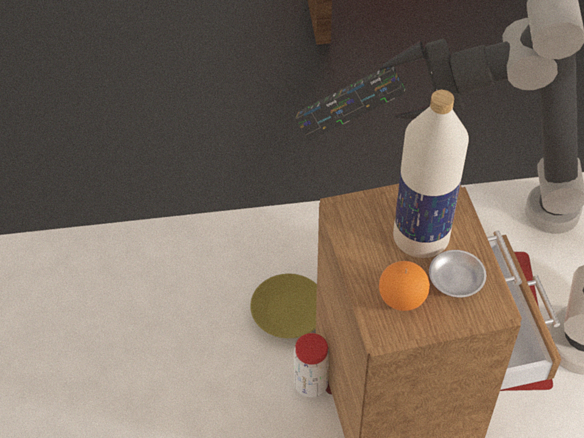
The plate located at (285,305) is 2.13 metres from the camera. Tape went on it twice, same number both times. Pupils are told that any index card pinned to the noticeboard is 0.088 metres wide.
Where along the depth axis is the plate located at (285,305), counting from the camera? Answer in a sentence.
The camera is 2.13 metres from the plate located at (285,305).
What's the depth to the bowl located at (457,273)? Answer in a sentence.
The camera is 1.66 metres from the bowl located at (457,273).
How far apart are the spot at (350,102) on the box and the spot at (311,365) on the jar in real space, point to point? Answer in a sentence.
It comes to 0.48 metres.
